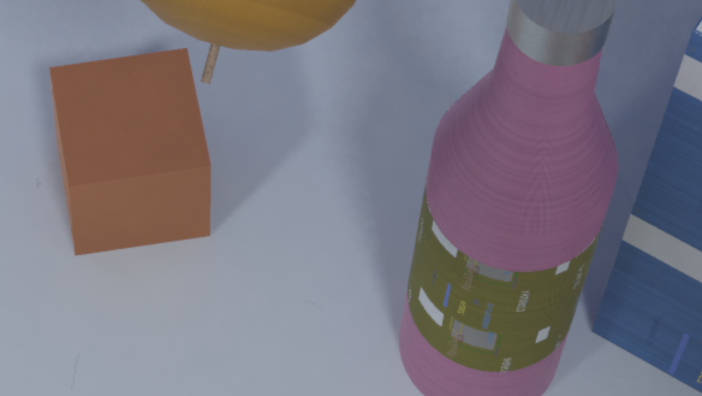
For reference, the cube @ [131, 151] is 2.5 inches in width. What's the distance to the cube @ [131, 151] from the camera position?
That's 38.2 inches.
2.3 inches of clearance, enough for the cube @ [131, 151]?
No.
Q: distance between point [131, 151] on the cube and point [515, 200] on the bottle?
Straight line: 8.1 inches.
